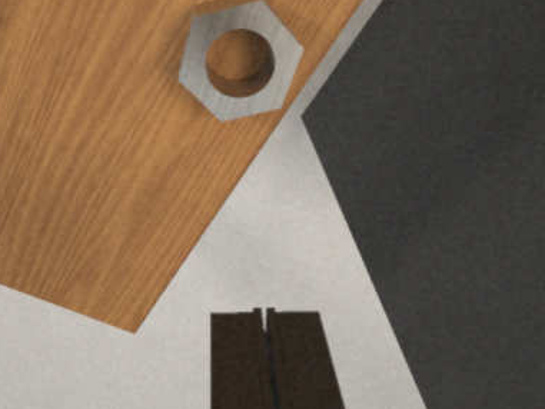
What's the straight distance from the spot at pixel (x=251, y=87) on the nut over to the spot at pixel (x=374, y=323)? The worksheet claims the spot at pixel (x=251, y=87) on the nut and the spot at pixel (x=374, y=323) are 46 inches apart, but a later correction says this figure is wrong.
41 inches

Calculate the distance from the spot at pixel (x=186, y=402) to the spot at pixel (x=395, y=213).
36.3 inches

